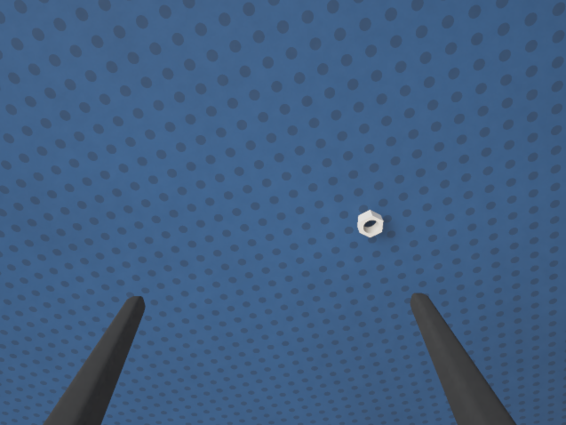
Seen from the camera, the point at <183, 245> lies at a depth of 0.168 m.
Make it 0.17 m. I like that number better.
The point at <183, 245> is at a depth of 0.168 m.
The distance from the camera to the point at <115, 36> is 0.123 m.
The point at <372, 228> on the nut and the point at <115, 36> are 0.122 m apart.
